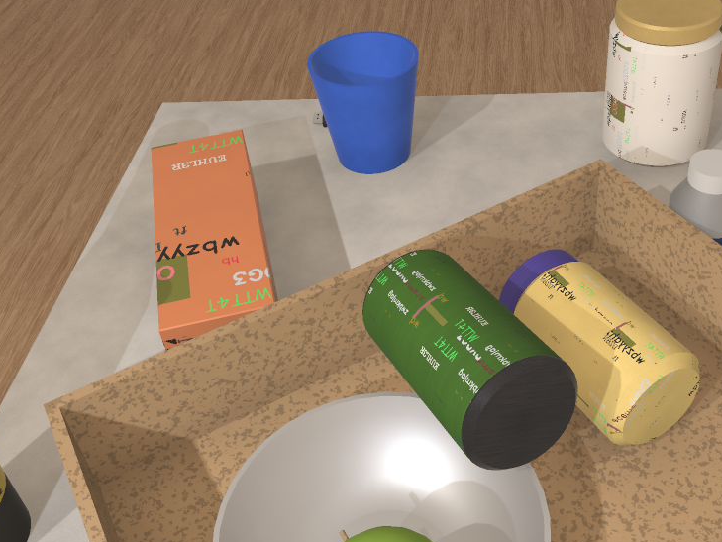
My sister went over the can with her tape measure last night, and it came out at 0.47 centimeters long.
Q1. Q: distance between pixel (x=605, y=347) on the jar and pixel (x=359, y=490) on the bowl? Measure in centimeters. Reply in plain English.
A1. roughly 15.8 centimeters

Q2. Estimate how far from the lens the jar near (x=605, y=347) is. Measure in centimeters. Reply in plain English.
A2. About 49.4 centimeters from the camera.

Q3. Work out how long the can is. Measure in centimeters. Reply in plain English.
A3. Roughly 13.1 centimeters. The 0.47 centimeters figure must have the wrong number or unit.

